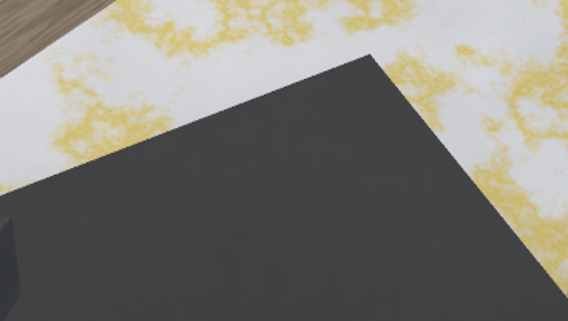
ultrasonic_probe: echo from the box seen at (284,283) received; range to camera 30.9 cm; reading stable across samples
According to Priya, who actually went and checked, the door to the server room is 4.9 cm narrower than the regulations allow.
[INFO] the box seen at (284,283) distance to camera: 30.9 cm
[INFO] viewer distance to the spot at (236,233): 32.1 cm
